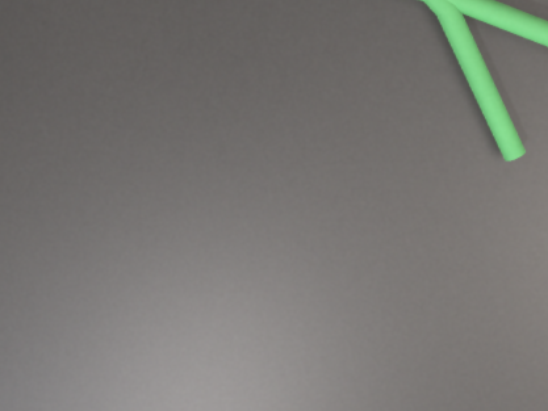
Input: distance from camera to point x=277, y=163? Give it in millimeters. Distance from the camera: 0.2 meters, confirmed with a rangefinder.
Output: 200 mm.
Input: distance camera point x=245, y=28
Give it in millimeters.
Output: About 190 mm.
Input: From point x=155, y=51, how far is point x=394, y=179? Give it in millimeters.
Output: About 86 mm.
